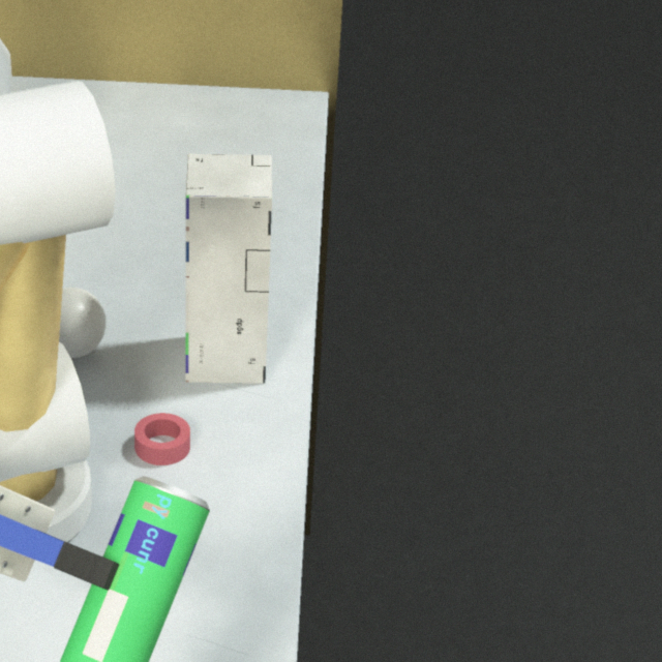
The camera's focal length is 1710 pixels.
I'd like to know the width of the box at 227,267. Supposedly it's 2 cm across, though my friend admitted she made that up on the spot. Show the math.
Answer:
Depth ≈ 151.1 cm
Edge pixels: (185, 267), (269, 269)
Size in pixels = √((269 − 185)² + (269 − 267)²) = 84 px
Actual size = depth × size in pixels / focal length = 151.1 × 84 / 1710 = 7.4 cm
